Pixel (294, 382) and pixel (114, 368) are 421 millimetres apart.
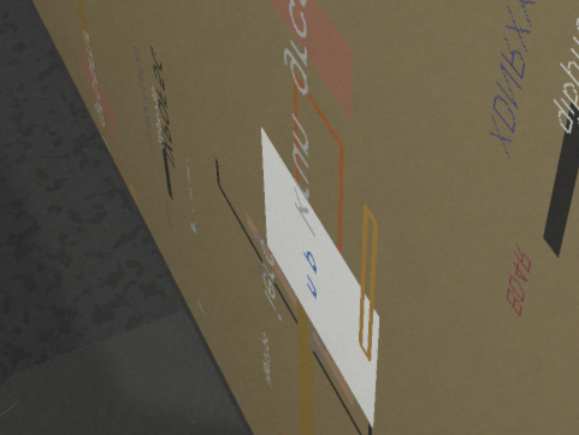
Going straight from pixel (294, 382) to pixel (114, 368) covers 421 millimetres.
